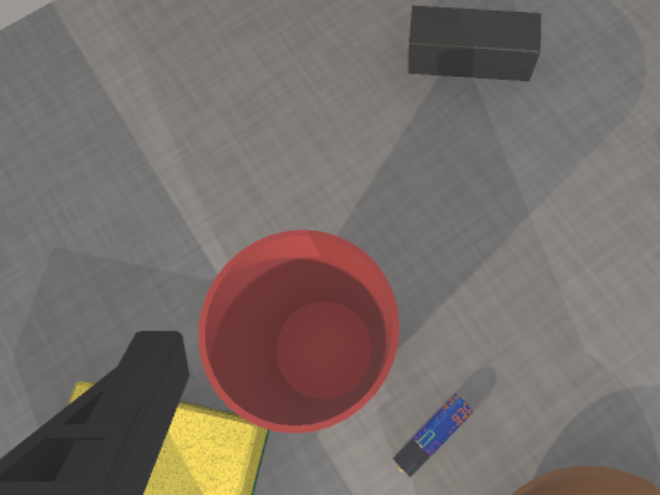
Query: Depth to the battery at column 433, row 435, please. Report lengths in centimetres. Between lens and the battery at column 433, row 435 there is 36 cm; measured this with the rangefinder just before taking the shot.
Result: 36
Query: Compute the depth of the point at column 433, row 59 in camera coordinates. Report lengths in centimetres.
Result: 41.1
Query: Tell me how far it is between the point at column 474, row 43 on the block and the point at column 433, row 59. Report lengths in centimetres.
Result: 3
